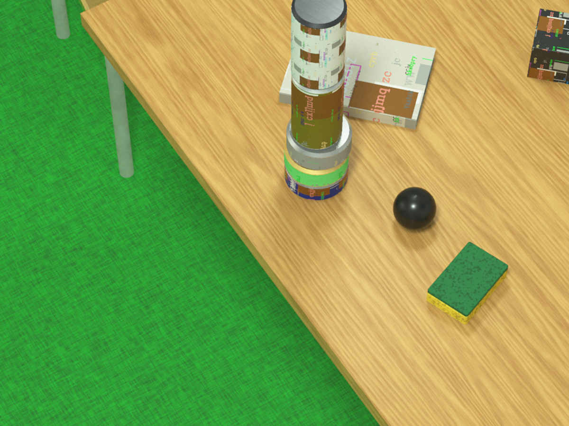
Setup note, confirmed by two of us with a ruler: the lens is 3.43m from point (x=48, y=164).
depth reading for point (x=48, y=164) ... 3.43m
